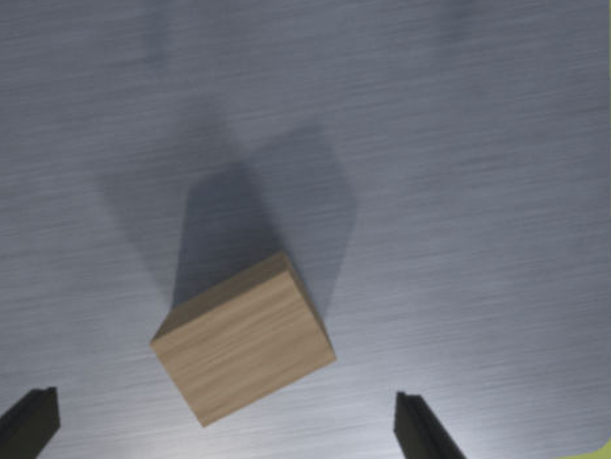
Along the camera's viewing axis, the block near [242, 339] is 12 cm out.
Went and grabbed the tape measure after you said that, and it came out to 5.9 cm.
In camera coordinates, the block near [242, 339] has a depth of 5.9 cm.
